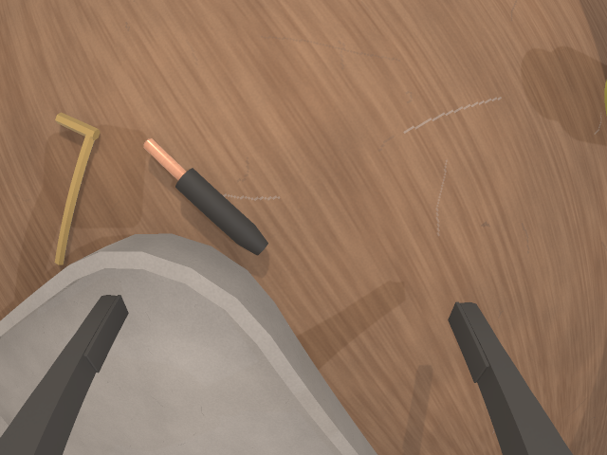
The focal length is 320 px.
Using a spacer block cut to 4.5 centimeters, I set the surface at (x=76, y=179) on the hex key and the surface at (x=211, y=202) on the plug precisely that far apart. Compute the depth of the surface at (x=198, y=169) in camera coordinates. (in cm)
8.1
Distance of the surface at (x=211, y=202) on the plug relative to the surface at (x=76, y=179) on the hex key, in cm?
4.5
